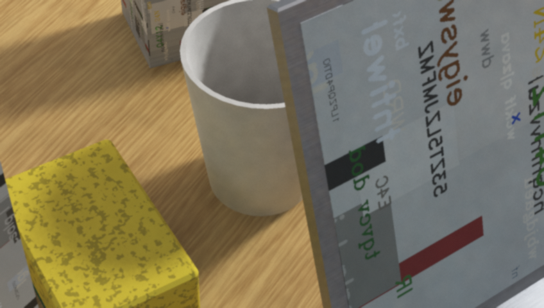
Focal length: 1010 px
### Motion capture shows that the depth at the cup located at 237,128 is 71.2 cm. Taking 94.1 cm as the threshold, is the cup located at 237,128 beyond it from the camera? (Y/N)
N

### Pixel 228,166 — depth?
Depth: 75.8 cm.

